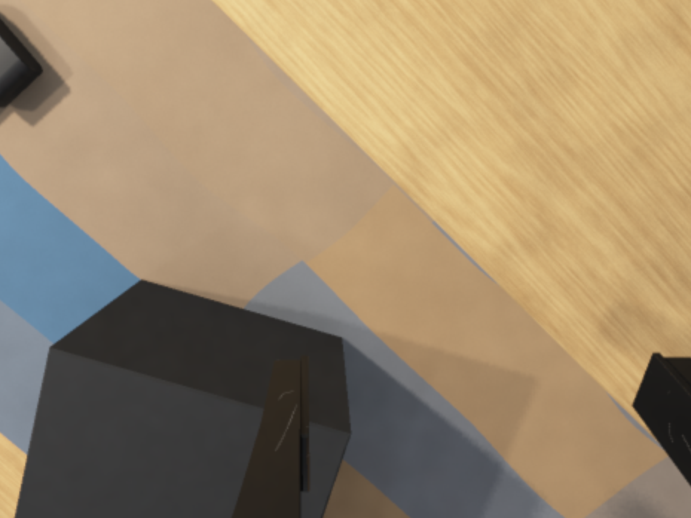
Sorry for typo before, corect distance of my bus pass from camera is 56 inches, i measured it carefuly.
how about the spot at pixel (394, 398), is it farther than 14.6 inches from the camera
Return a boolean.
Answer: False
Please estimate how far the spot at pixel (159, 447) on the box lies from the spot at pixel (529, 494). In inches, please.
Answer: 7.2 inches.
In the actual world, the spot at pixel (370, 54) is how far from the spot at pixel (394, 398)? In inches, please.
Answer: 5.9 inches.
